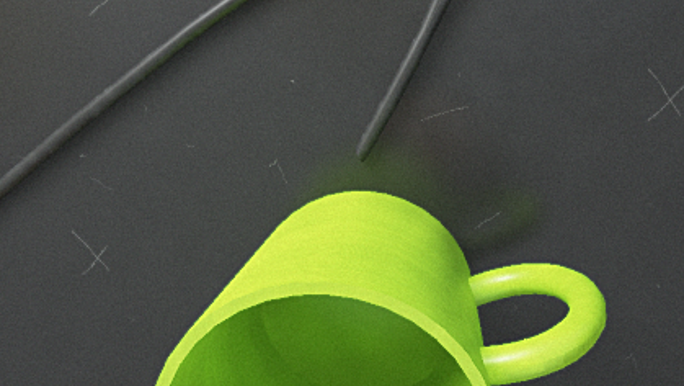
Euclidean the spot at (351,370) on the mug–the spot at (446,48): 13 cm.
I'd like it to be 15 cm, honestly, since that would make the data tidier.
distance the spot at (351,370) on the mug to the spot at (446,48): 13 cm.
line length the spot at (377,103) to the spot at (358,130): 1 cm.
